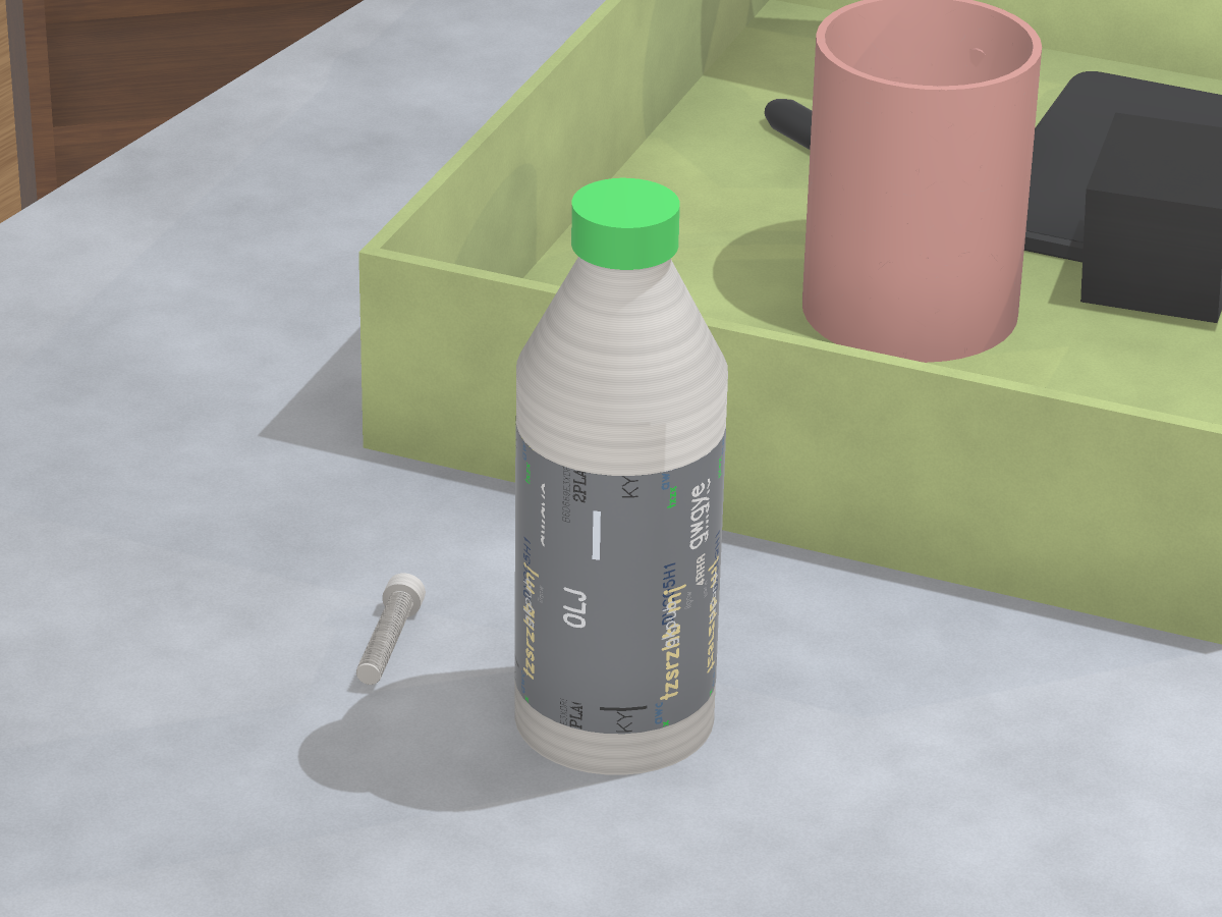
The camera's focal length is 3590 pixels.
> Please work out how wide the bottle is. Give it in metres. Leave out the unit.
0.06
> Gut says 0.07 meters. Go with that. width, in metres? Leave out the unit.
0.06
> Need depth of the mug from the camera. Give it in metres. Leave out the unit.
1.23
